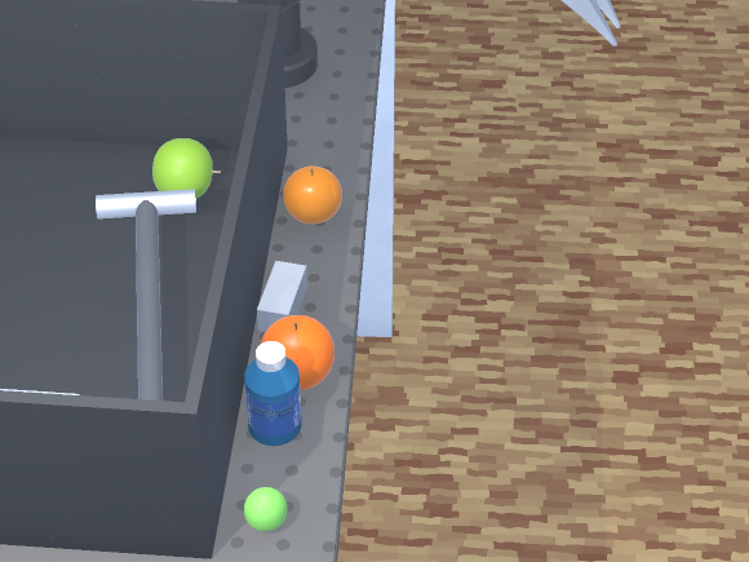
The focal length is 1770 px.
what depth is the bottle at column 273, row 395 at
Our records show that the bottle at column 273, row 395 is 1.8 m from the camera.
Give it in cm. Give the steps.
Distance from the camera = 180.0 cm (your figure)
There's nothing to calculate: the depth is 180.0 cm.
